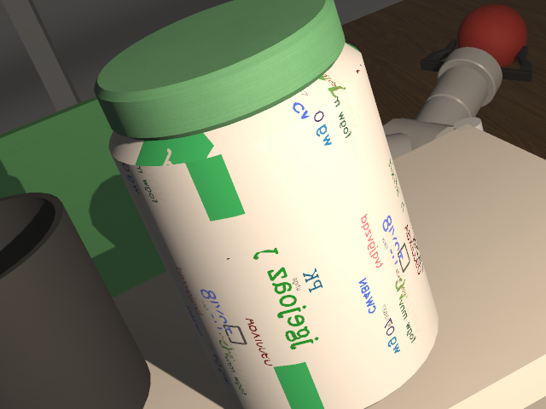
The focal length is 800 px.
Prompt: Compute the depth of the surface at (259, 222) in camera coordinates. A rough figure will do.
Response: roughly 22 cm

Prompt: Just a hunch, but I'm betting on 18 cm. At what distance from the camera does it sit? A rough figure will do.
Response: roughly 22 cm

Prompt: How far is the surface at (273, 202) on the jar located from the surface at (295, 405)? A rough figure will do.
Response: roughly 7 cm

